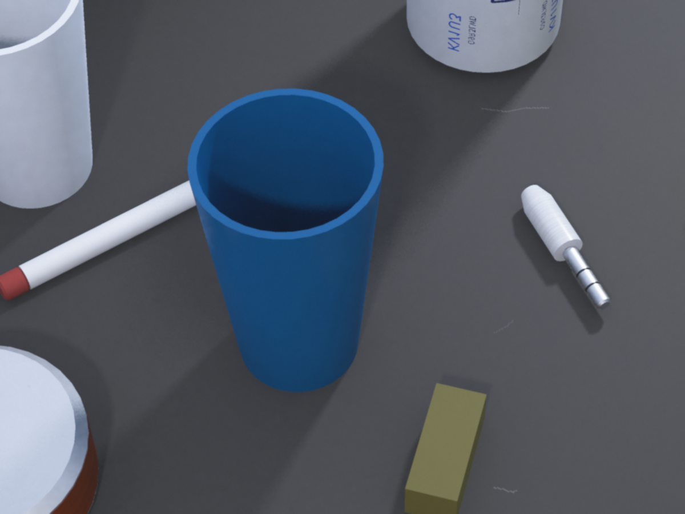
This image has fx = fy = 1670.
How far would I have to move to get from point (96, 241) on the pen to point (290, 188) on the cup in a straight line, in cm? approx. 10 cm
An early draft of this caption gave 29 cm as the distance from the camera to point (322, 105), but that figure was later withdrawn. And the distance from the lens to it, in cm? approx. 59 cm
